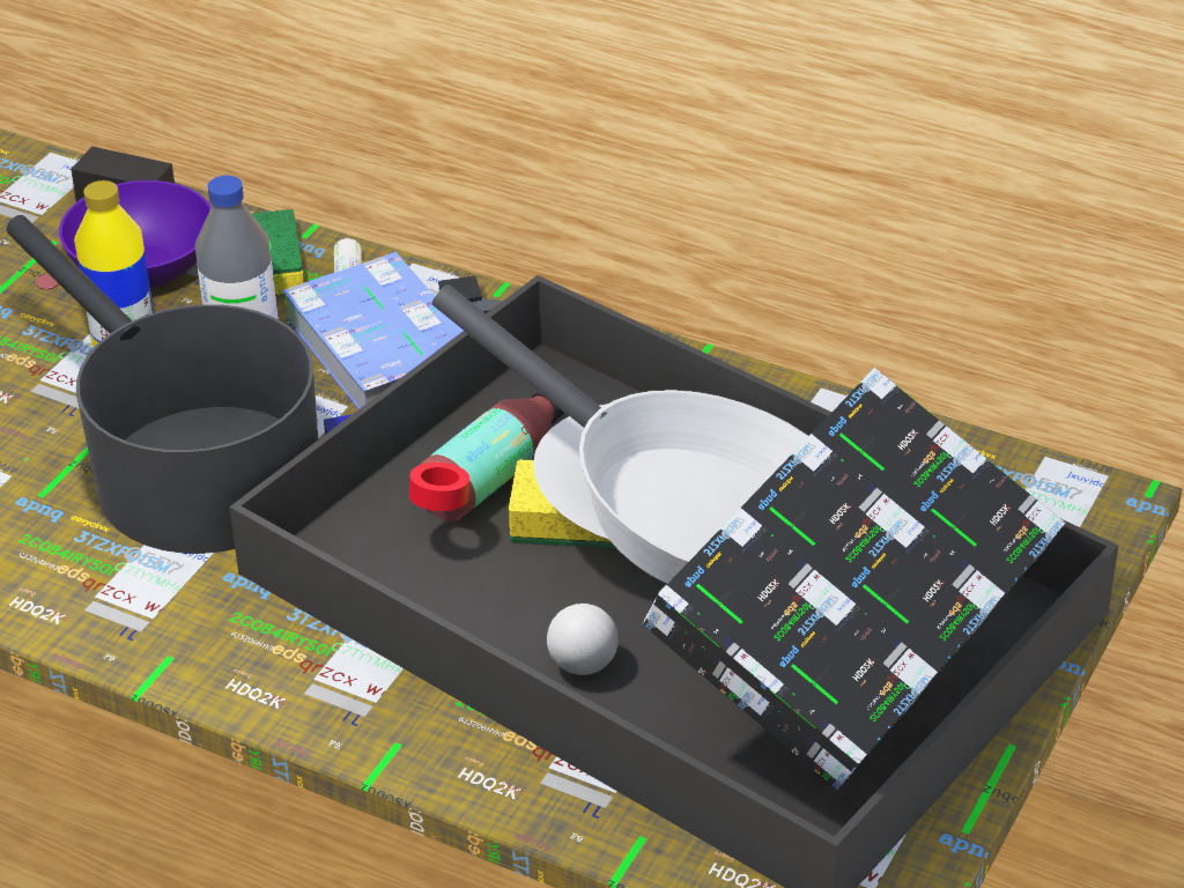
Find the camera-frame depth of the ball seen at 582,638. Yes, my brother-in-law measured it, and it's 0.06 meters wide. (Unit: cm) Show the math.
True span ≈ 6.0 cm, as given
Edges: (557, 664), (607, 614)
Span in pixels = √((607 − 557)² + (664 − 614)²) = 71 px
Focal length ≈ 2680 px
Depth = focal length × true span / span in pixels = 2680 × 6.0 / 71 = 226.5 cm
